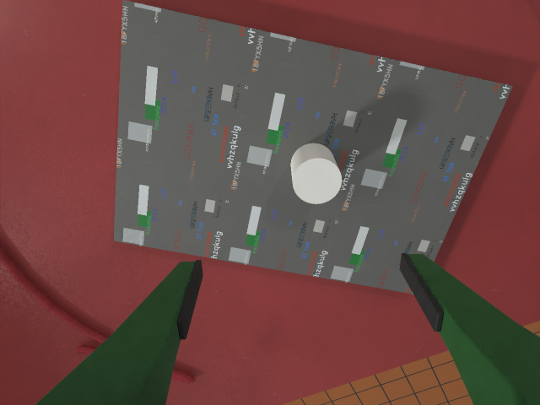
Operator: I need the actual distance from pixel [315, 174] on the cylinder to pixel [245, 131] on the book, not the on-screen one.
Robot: 4.9 cm.
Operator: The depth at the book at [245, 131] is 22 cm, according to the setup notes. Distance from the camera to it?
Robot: 22 cm.
